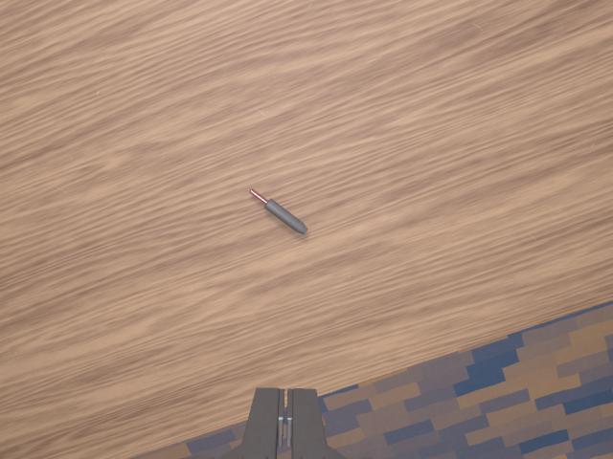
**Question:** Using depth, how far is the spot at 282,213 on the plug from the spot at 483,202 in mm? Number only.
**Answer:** 176

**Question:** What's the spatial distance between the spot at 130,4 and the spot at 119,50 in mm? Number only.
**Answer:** 36

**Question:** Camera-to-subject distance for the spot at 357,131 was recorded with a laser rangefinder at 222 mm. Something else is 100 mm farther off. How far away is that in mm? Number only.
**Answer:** 322

